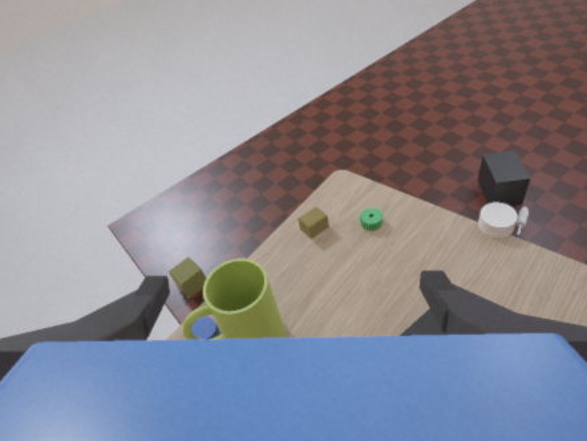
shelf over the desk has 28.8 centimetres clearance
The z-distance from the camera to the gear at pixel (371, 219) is 58.4 centimetres.
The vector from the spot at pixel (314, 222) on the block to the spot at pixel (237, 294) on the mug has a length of 14.9 centimetres.
